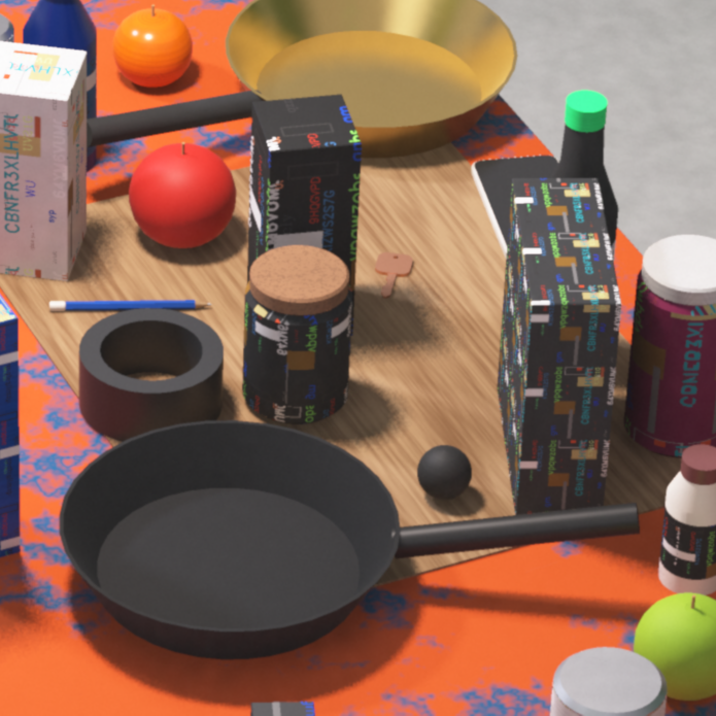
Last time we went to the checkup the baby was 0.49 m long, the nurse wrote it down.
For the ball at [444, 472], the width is 0.04 m.
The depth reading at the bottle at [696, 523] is 3.06 m.
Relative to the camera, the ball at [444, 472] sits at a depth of 3.15 m.
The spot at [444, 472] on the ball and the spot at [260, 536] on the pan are 0.14 m apart.
